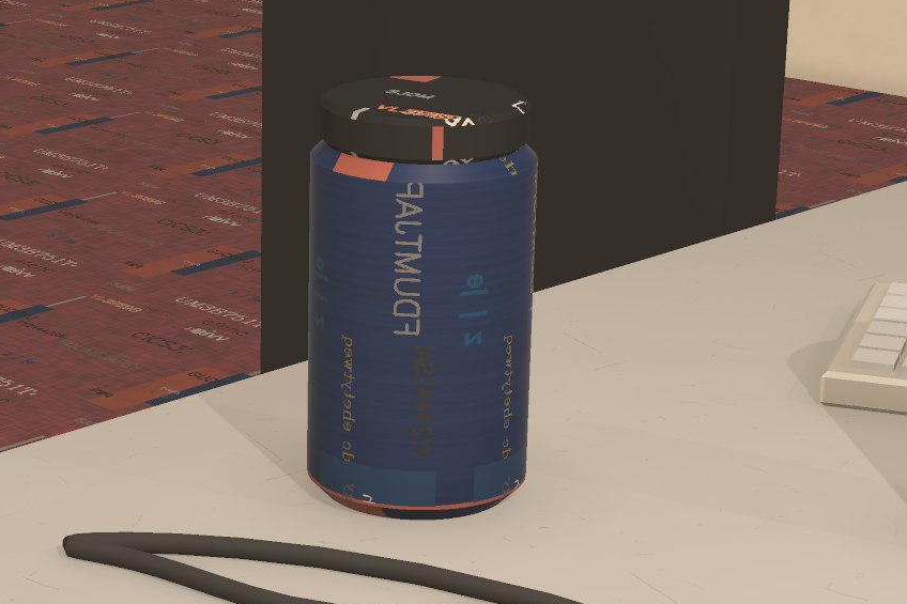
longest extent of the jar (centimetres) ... 15.1
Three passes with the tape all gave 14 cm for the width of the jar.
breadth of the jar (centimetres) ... 14
